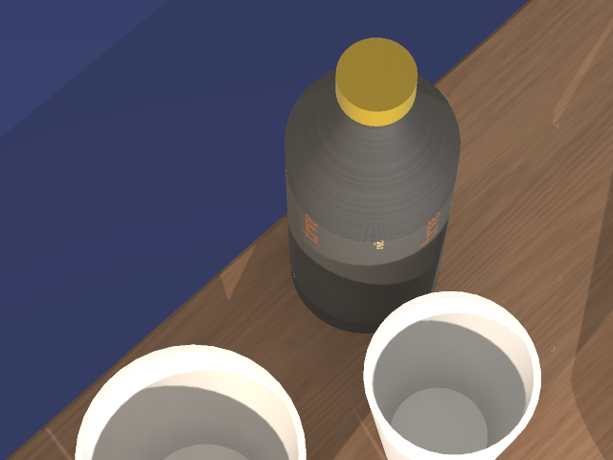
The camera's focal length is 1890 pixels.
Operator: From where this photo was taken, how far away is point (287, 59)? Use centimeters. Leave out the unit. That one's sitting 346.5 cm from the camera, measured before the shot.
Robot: 346.5
